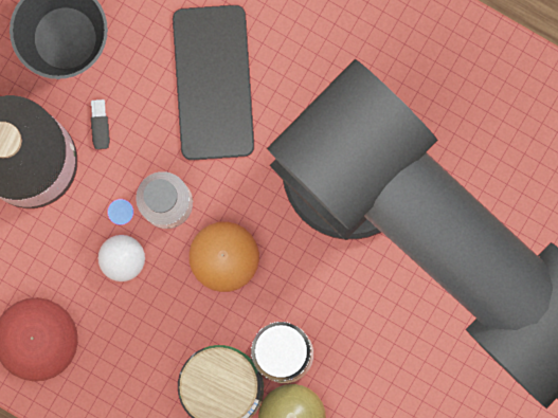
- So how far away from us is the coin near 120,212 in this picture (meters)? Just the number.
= 4.58
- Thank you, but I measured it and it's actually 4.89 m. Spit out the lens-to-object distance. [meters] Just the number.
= 4.89
